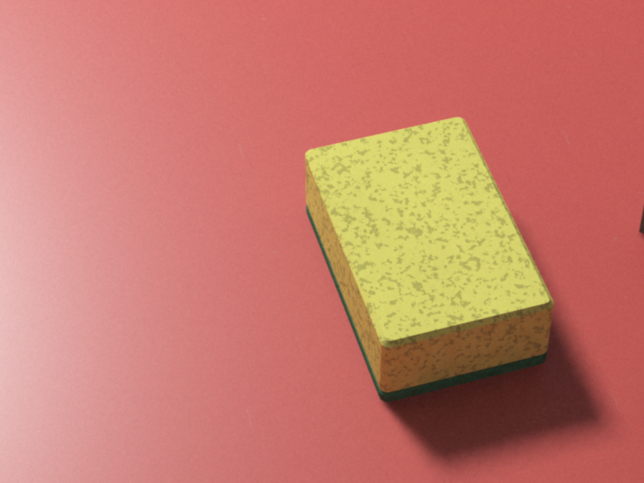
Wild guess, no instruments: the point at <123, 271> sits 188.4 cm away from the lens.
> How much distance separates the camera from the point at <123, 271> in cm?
The camera depth at the point at <123, 271> is 83.7 centimeters.
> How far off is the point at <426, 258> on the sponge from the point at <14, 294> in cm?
The Euclidean distance from the point at <426, 258> on the sponge to the point at <14, 294> measures 18.2 centimeters.
